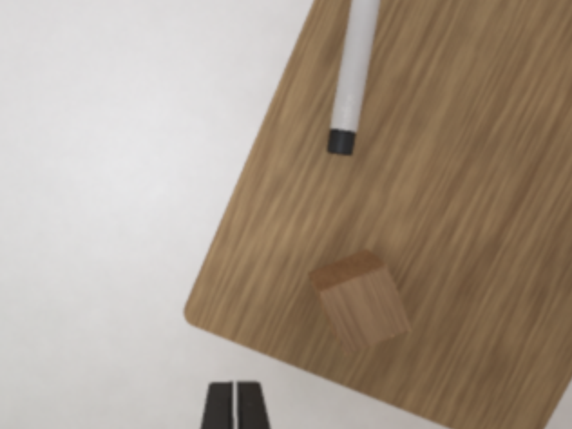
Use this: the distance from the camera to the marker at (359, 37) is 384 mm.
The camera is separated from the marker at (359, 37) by 384 mm.
